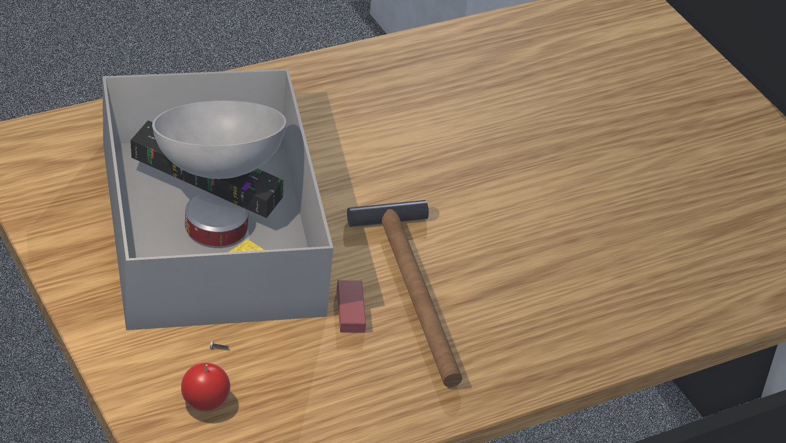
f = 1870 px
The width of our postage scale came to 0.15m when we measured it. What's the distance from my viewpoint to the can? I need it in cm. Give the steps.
True size: about 8.6 cm
Edges: (185, 209), (243, 235)
Apparent size = sqrt((243 - 185)^2 + (235 - 209)^2) = 64 px
Depth = focal length * true size / apparent size = 1870 * 8.6 / 64 = 251.3 cm
